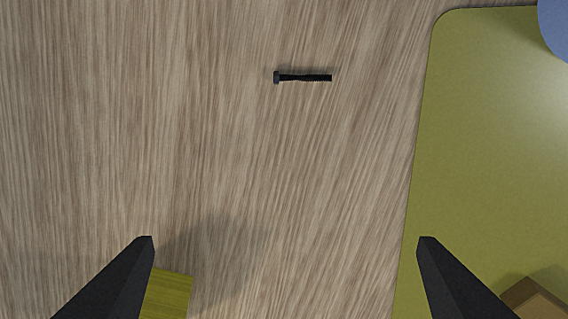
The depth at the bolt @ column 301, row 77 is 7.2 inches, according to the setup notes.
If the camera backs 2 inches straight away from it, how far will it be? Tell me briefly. That would be 9.2 inches.
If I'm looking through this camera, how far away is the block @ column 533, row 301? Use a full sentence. Seen from the camera, the block @ column 533, row 301 lies at a depth of 9.6 inches.
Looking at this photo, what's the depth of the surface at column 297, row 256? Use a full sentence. The surface at column 297, row 256 sits 9.4 inches from the camera.
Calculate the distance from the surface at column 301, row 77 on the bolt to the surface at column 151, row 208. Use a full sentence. The surface at column 301, row 77 on the bolt and the surface at column 151, row 208 are 4 inches apart.
